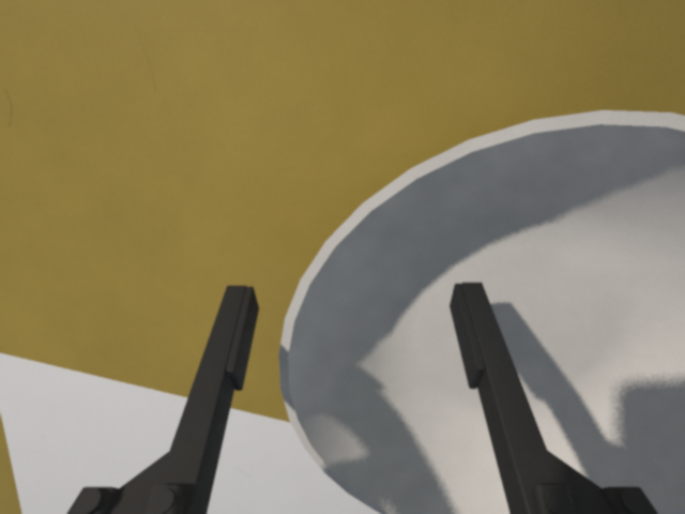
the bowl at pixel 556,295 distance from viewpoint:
14.4 centimeters
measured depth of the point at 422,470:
16.8 centimeters
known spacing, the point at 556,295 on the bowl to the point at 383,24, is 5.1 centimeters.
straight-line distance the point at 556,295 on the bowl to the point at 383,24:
5.1 centimeters
